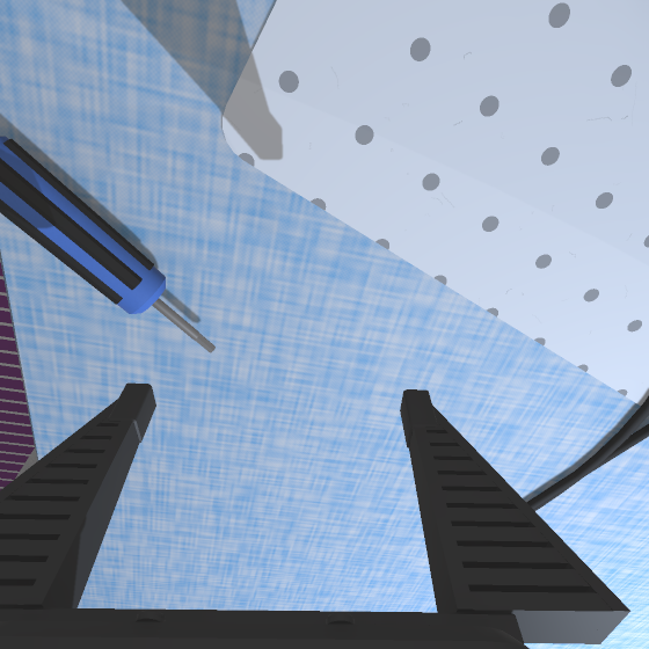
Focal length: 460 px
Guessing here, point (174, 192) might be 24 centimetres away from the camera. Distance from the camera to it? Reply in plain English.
Point (174, 192) has a depth from the camera of 18.3 centimetres.
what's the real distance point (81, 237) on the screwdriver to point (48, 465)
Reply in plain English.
Point (81, 237) on the screwdriver and point (48, 465) are 8.8 centimetres apart.
